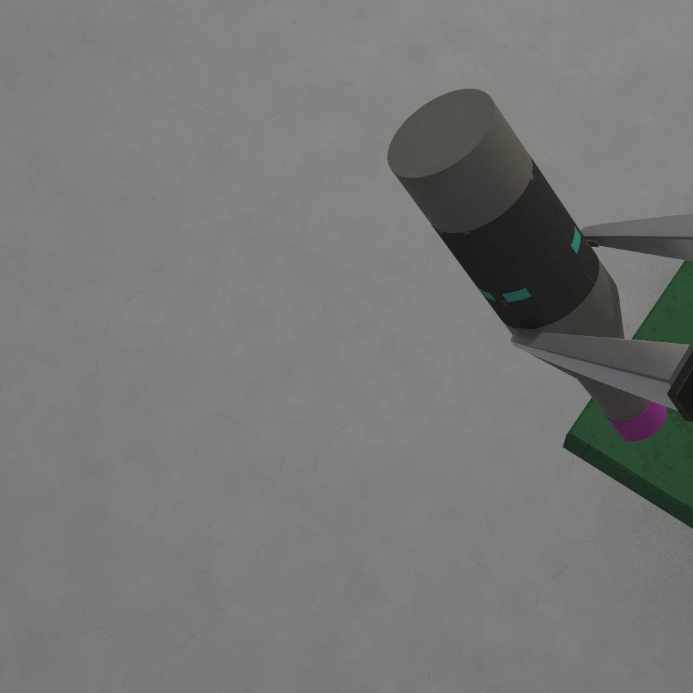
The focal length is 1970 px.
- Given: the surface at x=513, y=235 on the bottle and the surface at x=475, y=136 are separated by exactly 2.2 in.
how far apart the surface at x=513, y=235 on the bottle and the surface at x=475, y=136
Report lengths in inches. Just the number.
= 2.2
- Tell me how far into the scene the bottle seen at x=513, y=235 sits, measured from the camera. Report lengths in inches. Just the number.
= 38
